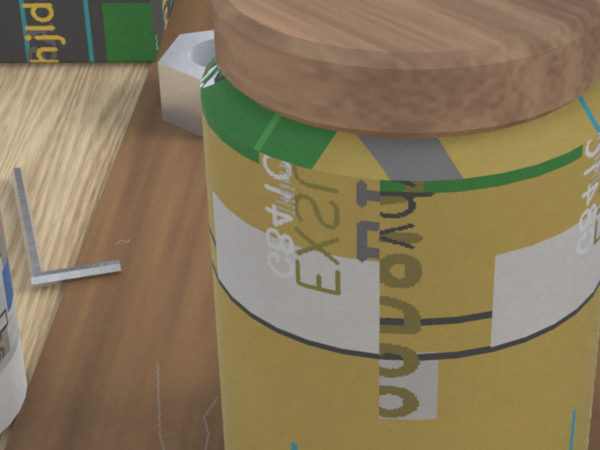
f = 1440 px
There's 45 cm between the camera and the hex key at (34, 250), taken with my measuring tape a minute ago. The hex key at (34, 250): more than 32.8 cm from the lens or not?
Yes.

